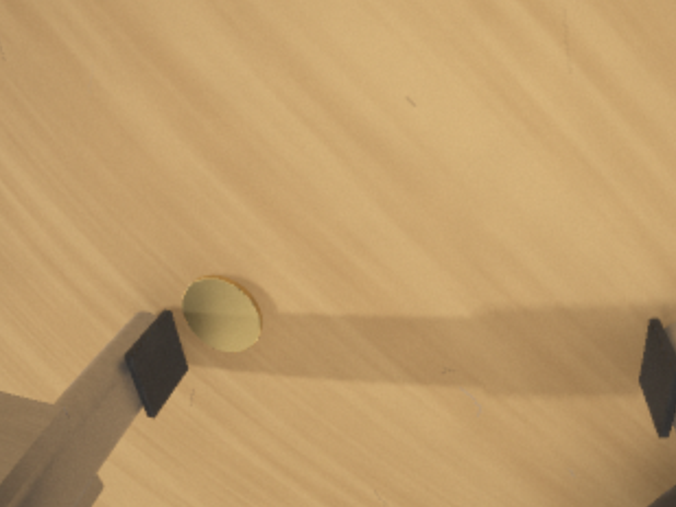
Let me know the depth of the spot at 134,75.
Seen from the camera, the spot at 134,75 lies at a depth of 11.1 cm.
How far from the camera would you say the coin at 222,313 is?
The coin at 222,313 is at a depth of 13 cm.
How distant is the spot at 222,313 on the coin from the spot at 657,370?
The 3D distance between the spot at 222,313 on the coin and the spot at 657,370 comes to 9.6 cm.
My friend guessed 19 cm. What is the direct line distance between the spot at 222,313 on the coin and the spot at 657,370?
Measured point to point, the spot at 222,313 on the coin and the spot at 657,370 are 9.6 cm apart.
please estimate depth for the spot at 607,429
Relative to the camera, the spot at 607,429 sits at a depth of 12.4 cm.
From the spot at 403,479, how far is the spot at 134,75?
Going straight from the spot at 403,479 to the spot at 134,75 covers 11.9 cm.
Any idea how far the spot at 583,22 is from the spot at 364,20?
Measured in 3D, the distance from the spot at 583,22 to the spot at 364,20 is 3.9 cm.
